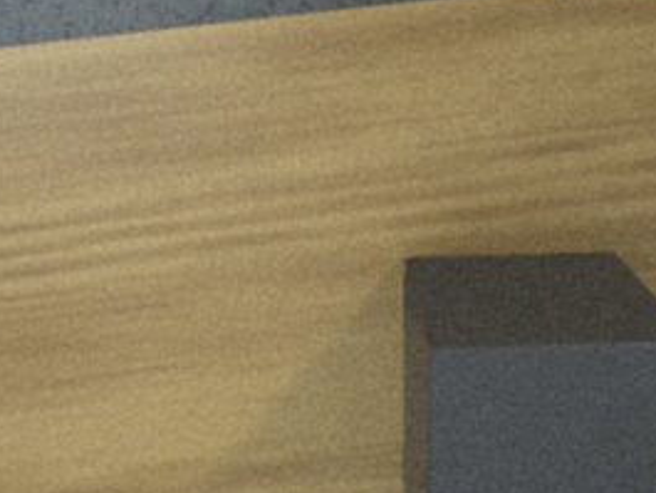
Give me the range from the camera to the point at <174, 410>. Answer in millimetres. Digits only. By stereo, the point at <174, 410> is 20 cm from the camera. 200
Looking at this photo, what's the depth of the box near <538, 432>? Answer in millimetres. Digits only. 152
